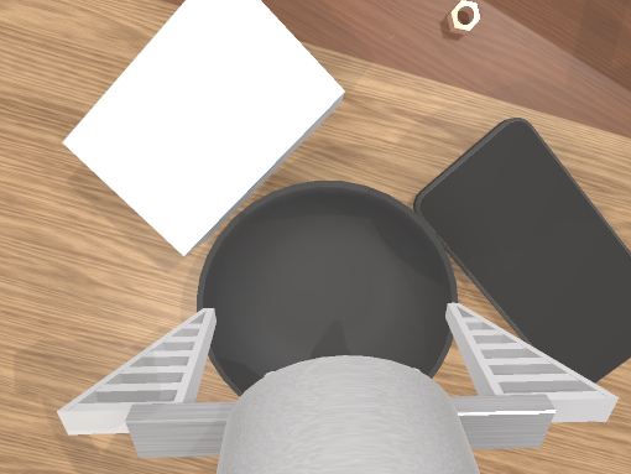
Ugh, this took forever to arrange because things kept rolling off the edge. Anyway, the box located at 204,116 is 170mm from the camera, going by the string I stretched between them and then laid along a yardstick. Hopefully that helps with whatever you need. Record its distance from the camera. 170mm
